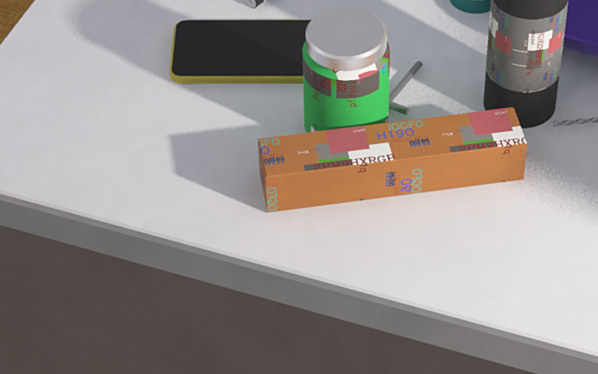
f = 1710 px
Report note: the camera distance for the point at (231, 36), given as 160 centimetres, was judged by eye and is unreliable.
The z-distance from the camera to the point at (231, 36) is 146.4 centimetres.
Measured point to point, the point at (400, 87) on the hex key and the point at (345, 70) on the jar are 12.3 centimetres apart.
